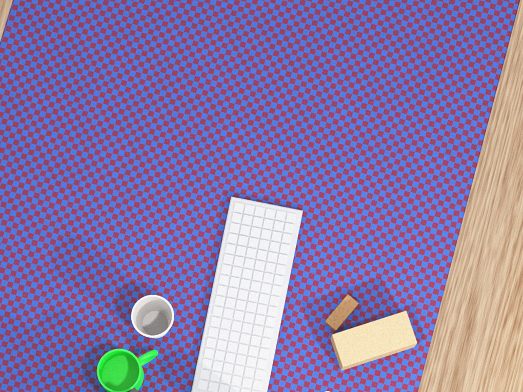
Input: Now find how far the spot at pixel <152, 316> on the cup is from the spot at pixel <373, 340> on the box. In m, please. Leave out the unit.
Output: 0.39
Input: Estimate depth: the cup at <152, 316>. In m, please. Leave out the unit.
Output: 3.63
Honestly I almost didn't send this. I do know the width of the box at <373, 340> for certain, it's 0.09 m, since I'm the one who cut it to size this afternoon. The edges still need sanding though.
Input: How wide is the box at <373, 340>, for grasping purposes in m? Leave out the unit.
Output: 0.09
